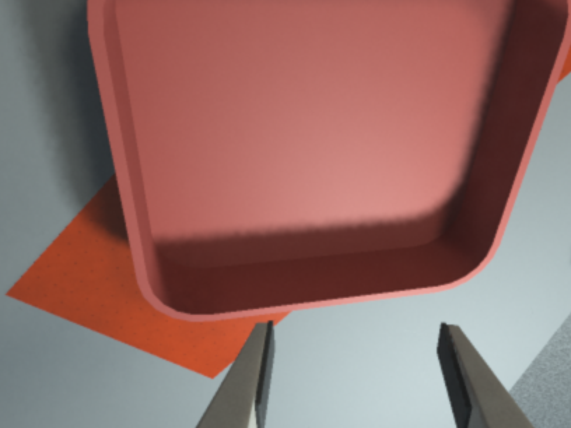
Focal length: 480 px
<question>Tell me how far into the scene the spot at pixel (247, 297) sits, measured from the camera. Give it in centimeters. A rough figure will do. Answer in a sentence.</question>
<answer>Measured from the camera, the spot at pixel (247, 297) is 38 cm away.</answer>
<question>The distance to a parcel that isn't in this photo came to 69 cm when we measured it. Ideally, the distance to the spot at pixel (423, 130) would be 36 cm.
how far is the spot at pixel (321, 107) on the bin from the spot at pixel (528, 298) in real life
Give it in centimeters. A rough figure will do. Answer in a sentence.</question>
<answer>The direct distance between the spot at pixel (321, 107) on the bin and the spot at pixel (528, 298) works out to 35 cm.</answer>
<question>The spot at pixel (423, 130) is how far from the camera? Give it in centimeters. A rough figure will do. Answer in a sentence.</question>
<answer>The distance from the camera to the spot at pixel (423, 130) is 37 cm.</answer>
